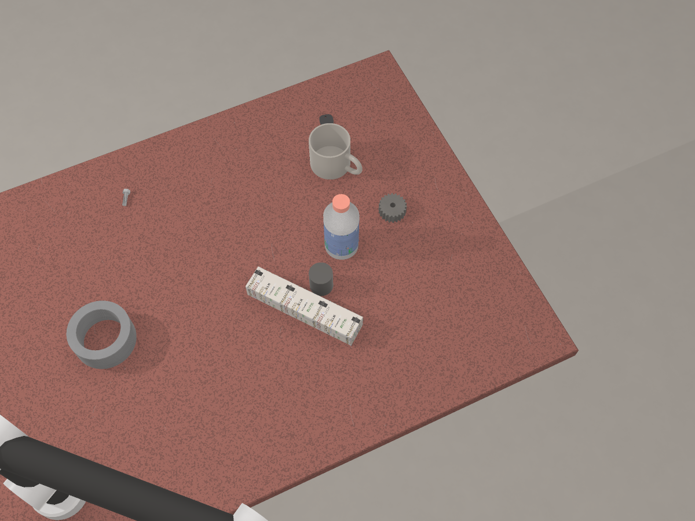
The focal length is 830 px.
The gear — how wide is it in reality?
Around 0.05 metres
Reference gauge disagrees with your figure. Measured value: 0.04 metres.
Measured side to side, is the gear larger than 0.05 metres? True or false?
False
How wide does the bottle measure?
Around 0.05 metres
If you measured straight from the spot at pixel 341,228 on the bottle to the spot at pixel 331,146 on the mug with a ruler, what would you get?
Around 0.21 metres
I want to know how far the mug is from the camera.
Around 1.29 metres
